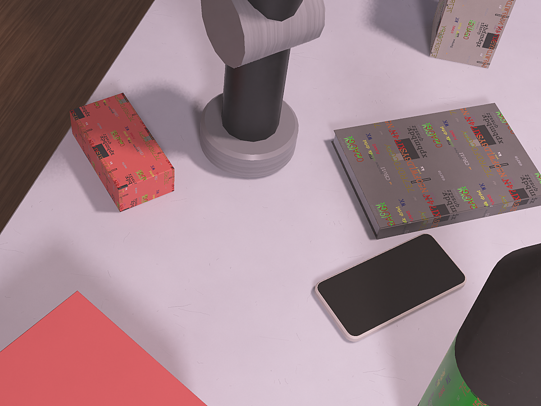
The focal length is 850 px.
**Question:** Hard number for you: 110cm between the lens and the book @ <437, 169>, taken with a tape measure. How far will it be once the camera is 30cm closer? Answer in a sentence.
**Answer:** Going by the figure you gave, it's 80cm.

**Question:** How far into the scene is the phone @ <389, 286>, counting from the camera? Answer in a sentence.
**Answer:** That's 99.7cm.

